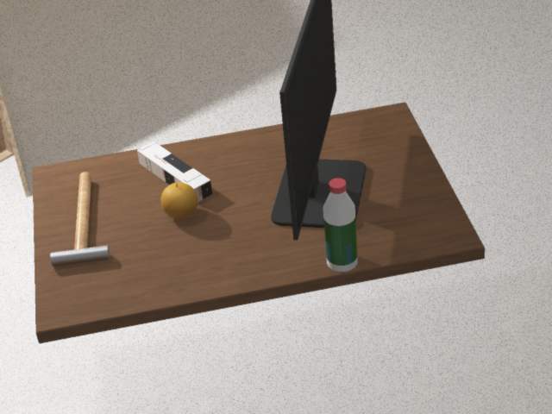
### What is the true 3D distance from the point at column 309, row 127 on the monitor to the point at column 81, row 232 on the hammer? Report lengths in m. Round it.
0.5 metres

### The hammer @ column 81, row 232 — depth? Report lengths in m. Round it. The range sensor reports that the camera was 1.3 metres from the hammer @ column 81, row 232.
1.3 metres

